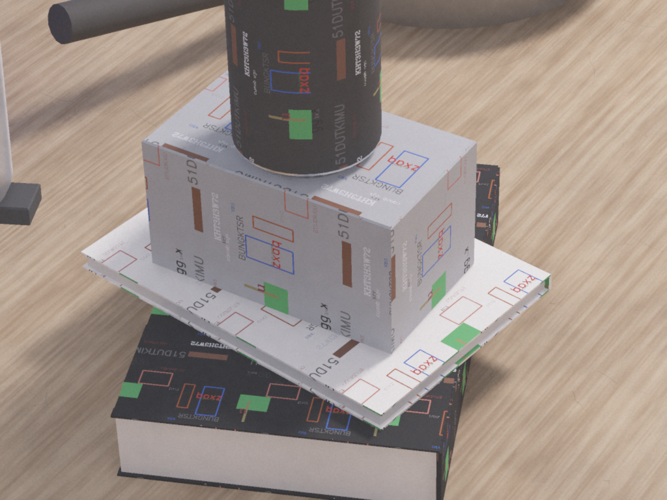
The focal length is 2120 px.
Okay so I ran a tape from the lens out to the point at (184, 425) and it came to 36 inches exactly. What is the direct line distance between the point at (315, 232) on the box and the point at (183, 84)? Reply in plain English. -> Straight-line distance, the point at (315, 232) on the box to the point at (183, 84): 11.7 inches.
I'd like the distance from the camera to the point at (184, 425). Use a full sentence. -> In camera coordinates, the point at (184, 425) has a depth of 36 inches.
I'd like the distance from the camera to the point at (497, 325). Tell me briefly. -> The depth at the point at (497, 325) is 37.7 inches.
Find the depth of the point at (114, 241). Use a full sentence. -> The z-distance from the camera to the point at (114, 241) is 39.5 inches.
